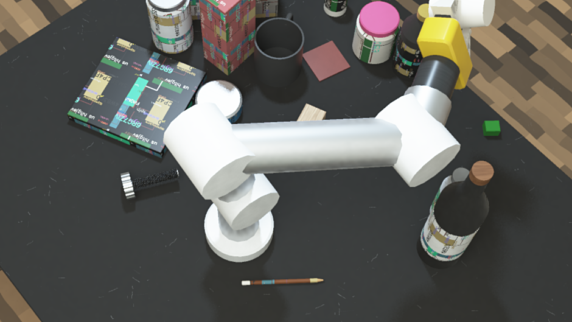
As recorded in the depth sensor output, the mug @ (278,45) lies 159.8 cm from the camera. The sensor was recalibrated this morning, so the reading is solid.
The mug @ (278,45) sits 159.8 cm from the camera.
